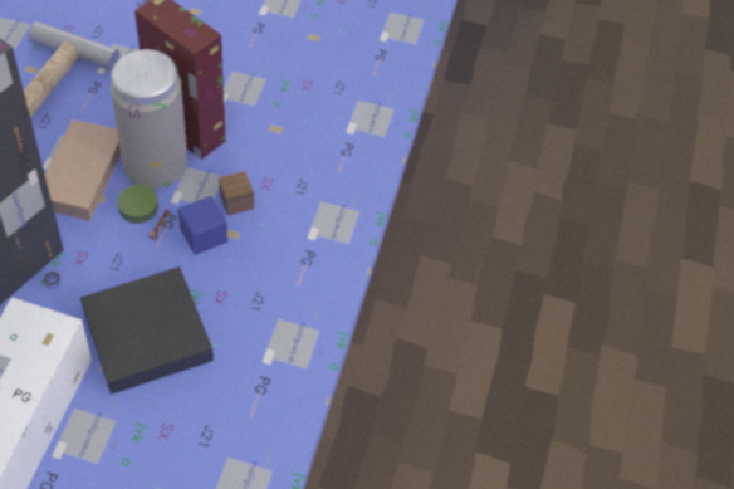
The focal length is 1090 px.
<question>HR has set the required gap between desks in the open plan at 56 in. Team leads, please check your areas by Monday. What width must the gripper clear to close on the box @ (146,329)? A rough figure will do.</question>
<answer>4 in.</answer>
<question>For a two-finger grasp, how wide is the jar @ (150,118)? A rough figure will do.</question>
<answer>3 in.</answer>
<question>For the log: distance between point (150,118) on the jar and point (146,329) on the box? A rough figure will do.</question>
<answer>8 in.</answer>
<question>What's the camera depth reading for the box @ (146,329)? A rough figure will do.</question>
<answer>40 in.</answer>
